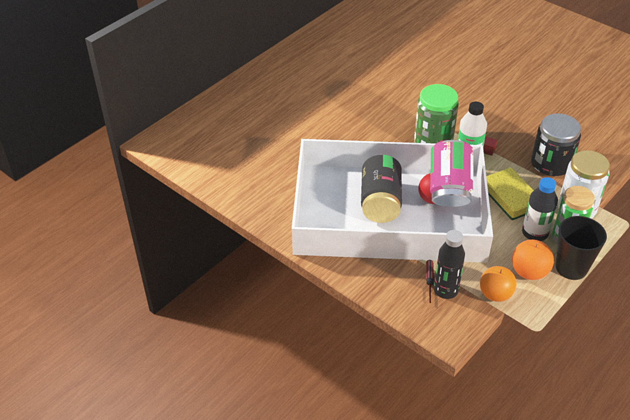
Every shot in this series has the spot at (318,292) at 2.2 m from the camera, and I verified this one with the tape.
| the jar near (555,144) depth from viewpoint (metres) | 1.63 |
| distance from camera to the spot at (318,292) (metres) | 2.2 |
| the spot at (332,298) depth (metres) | 2.19 |
